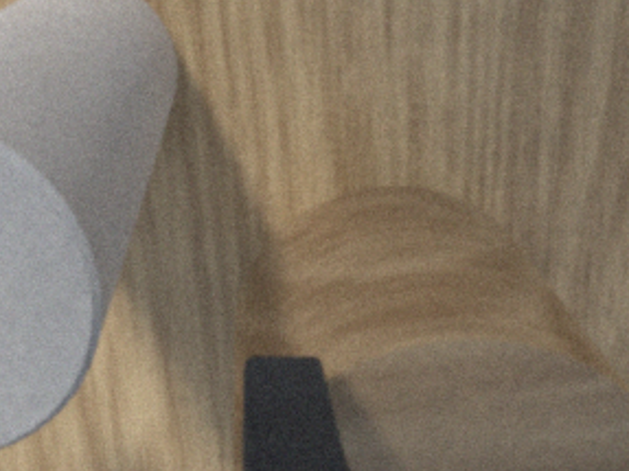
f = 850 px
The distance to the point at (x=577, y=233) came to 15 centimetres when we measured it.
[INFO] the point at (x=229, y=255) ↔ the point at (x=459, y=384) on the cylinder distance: 6 centimetres
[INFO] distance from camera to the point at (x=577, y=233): 15 centimetres
